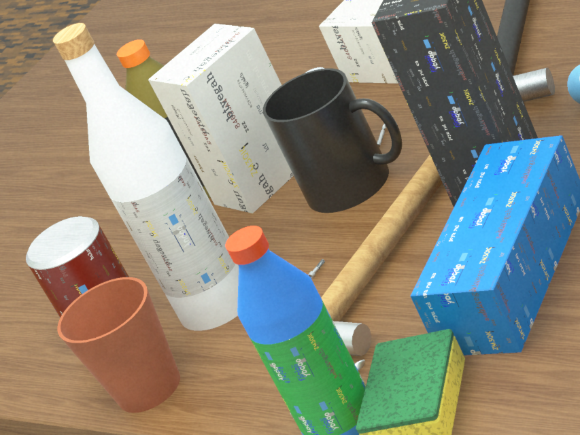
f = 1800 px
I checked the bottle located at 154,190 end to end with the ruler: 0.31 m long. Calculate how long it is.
0.31 m.

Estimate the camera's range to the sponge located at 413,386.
1.4 m.

